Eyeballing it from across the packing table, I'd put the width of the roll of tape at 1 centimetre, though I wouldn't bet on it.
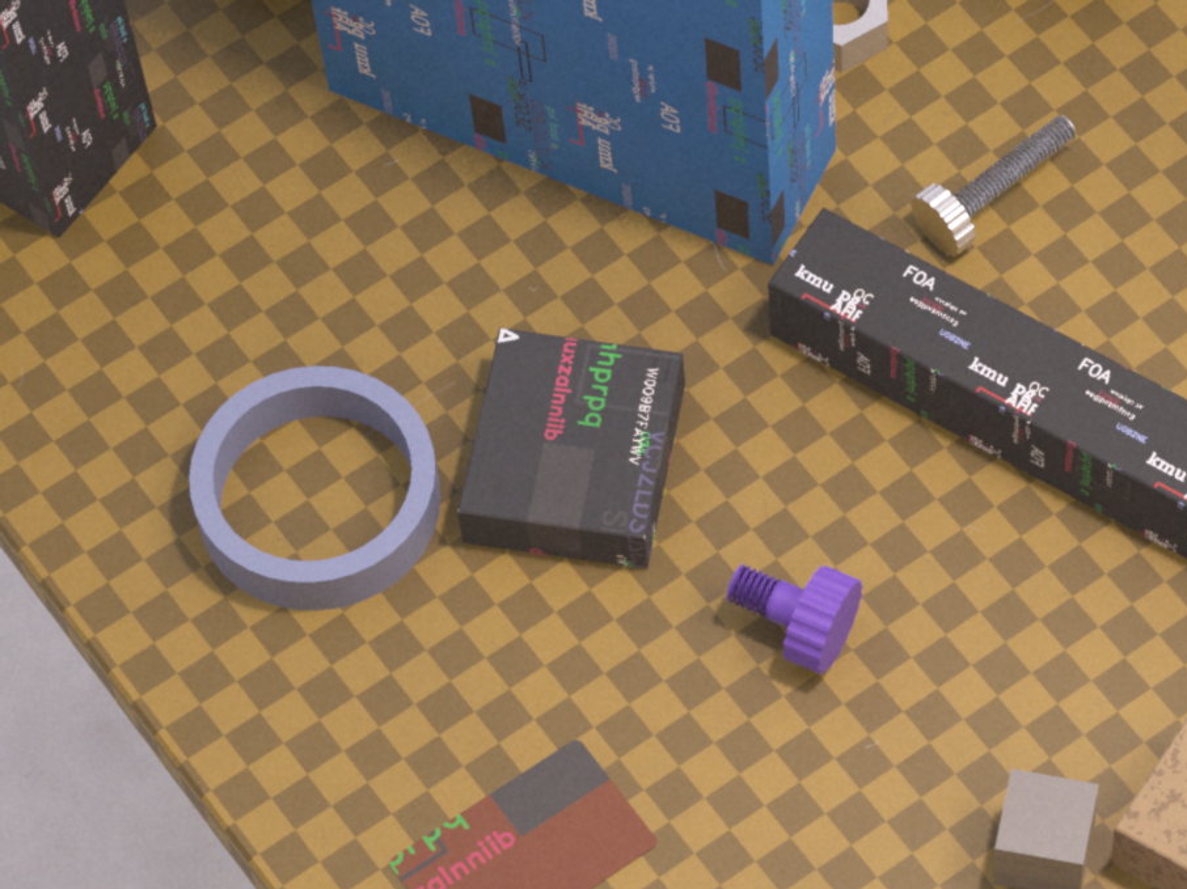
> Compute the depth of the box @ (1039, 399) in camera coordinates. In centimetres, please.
180
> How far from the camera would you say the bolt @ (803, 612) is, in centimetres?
176
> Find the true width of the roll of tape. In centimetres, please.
9
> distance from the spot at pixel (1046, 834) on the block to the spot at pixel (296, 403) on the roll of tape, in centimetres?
35
